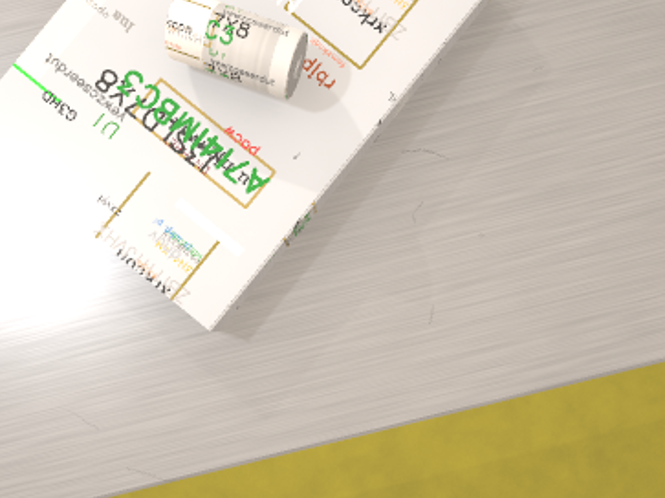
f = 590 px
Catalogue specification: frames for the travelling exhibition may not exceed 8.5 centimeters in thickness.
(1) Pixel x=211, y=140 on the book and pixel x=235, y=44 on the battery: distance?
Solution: Going straight from pixel x=211, y=140 on the book to pixel x=235, y=44 on the battery covers 4 centimeters.
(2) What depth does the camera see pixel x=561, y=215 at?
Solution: The camera depth at pixel x=561, y=215 is 27.1 centimeters.
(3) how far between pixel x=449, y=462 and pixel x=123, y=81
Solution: The Euclidean distance from pixel x=449, y=462 to pixel x=123, y=81 measures 78.3 centimeters.
